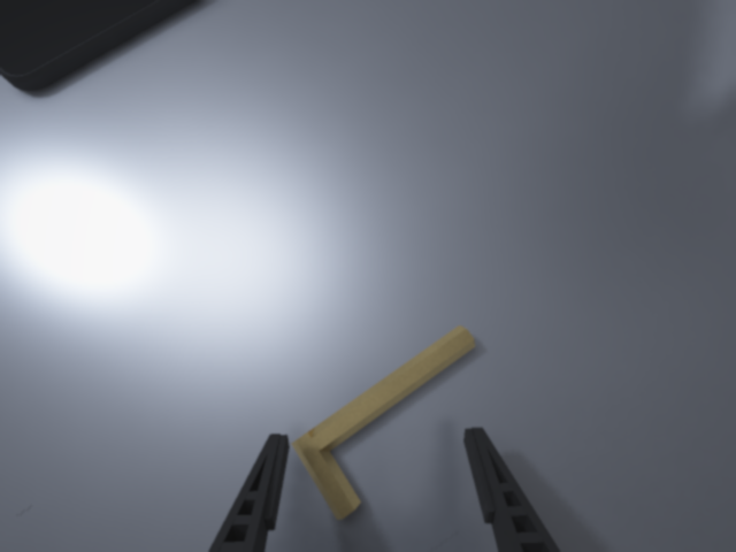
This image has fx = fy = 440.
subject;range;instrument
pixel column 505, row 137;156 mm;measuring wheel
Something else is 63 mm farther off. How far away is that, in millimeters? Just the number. 219
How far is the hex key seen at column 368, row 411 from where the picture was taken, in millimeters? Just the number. 125
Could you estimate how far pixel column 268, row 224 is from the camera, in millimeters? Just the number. 146
